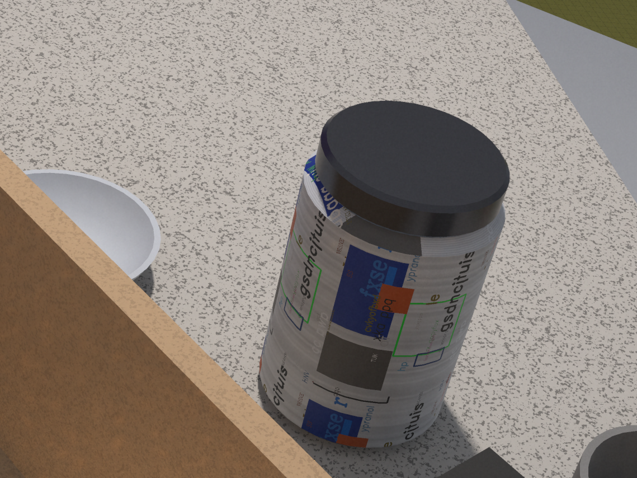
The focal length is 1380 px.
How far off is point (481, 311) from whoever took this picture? around 68 cm
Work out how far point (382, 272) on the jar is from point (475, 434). around 12 cm
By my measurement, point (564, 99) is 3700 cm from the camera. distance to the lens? That 3700 cm doesn't fit this picture. I'd estimate 87 cm.
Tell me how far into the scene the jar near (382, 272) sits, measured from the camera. around 52 cm
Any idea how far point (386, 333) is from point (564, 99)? around 37 cm
